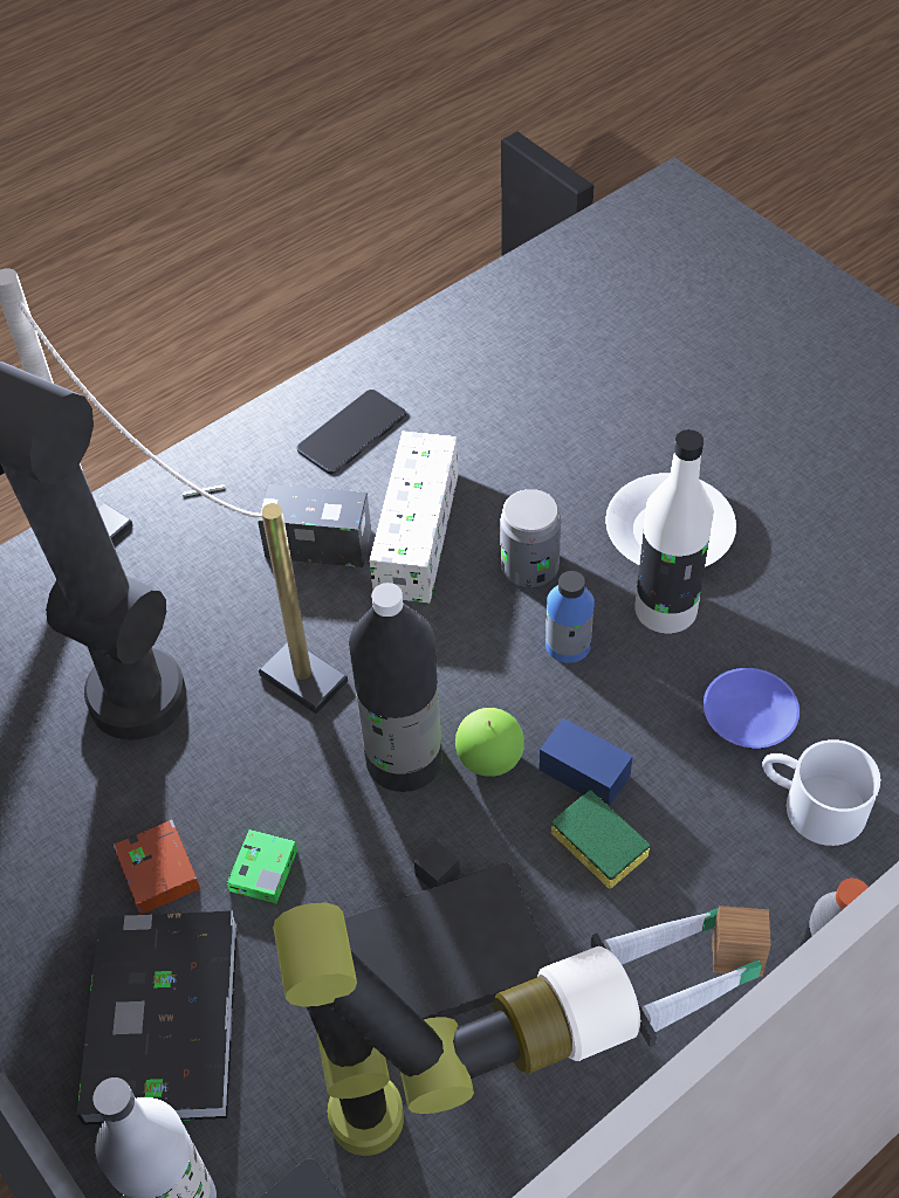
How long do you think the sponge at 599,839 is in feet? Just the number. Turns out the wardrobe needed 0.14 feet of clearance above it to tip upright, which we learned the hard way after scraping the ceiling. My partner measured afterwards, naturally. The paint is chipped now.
0.3
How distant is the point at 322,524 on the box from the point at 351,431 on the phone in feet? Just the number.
0.7
